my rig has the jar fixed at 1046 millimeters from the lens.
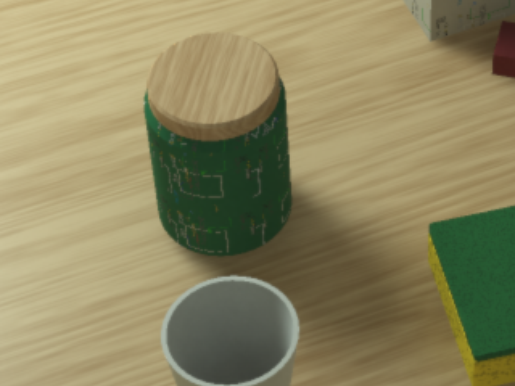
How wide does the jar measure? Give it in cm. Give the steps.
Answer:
Distance = 104.6 cm, as given
Edges: (151, 148), (287, 140)
Size in the image = √((287 - 151)² + (148 - 140)²) = 136 px
Focal length ≈ 1840 px
True size = distance × size in the image / focal length = 104.6 × 136 / 1840 = 7.7 cm
